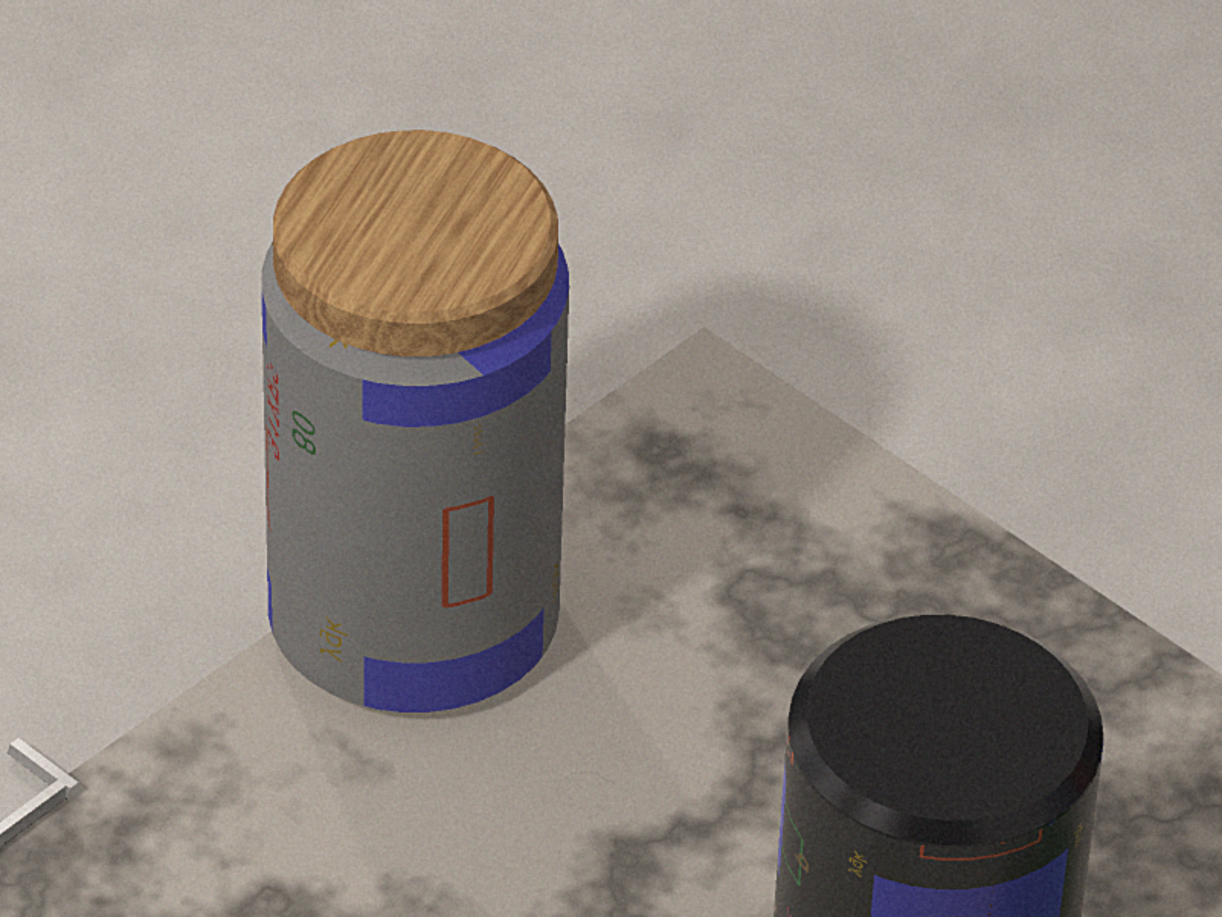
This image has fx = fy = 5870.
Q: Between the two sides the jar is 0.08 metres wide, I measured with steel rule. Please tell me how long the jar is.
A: 0.16 metres
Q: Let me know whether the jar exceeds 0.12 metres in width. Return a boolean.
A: false
